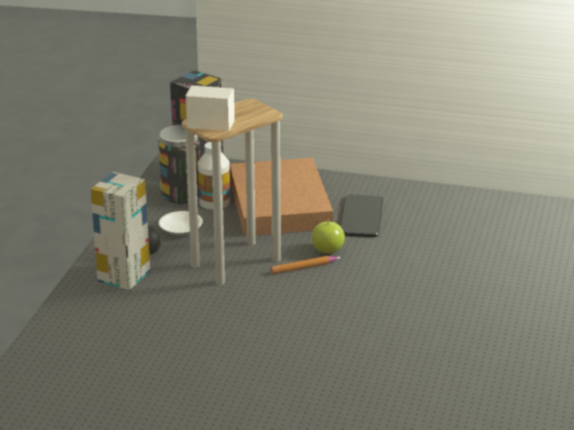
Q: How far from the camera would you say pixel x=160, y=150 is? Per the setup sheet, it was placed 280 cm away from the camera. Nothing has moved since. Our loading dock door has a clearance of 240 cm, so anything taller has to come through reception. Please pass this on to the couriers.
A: 280 cm
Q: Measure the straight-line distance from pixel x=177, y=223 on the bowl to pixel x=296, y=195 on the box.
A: 23 cm
